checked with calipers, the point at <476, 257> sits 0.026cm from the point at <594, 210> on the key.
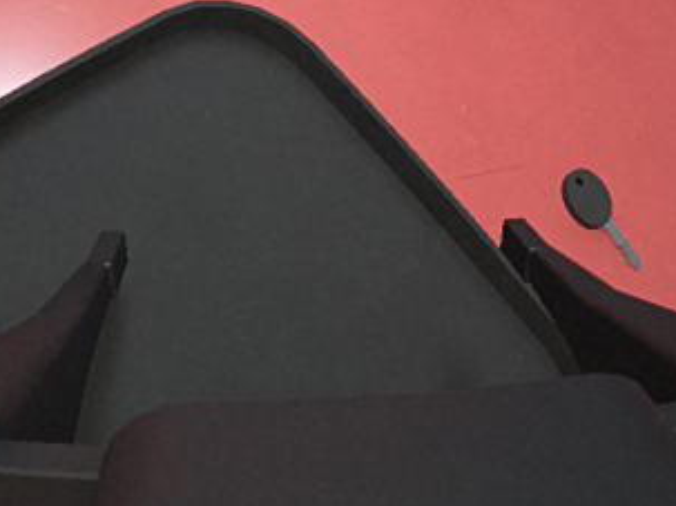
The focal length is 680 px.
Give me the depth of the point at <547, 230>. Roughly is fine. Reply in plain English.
About 24cm.

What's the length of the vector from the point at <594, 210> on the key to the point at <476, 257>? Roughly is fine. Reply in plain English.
It looks closer to 7cm, so I'd double-check that 0.026cm.

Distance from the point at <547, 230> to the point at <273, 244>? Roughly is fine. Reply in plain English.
I'd say 11cm.

